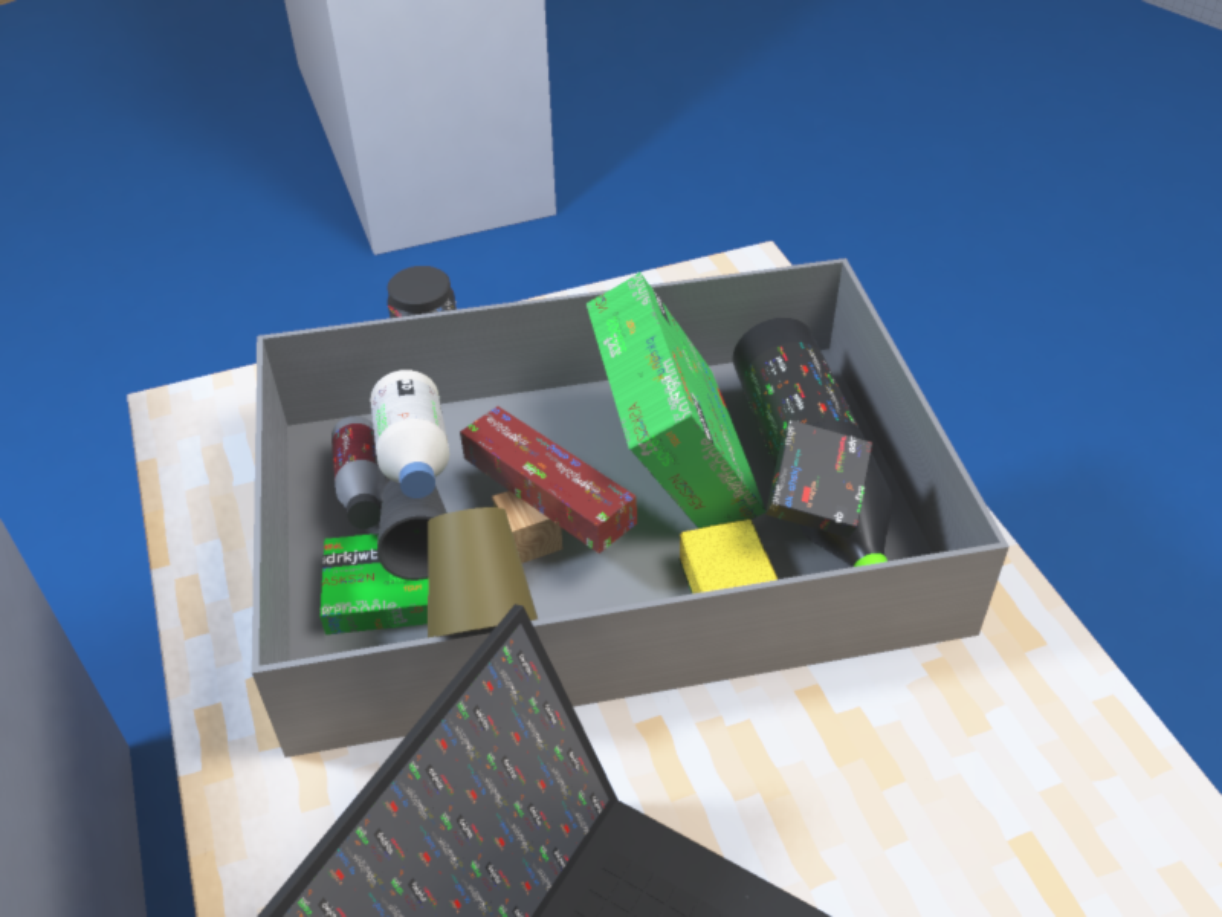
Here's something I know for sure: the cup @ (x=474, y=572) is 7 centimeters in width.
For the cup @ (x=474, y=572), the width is 7 centimeters.
